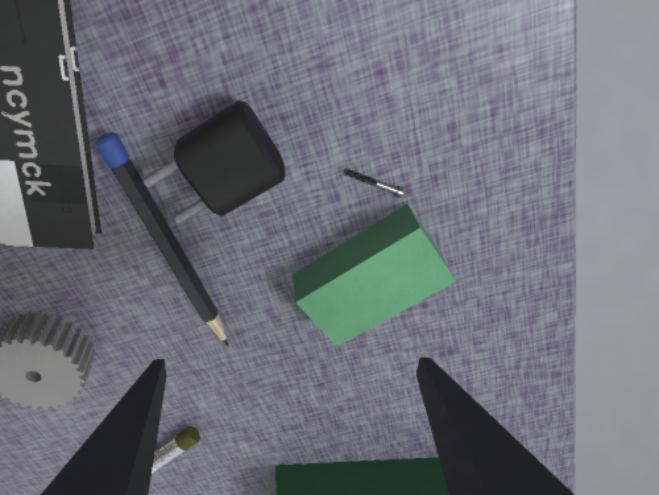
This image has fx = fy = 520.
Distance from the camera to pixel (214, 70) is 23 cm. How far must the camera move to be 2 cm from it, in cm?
That would be 21 cm.
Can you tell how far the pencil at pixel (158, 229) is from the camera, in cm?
The camera is 26 cm from the pencil at pixel (158, 229).
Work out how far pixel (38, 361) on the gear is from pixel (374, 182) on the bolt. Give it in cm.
It comes to 21 cm.
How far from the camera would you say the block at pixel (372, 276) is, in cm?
27 cm.
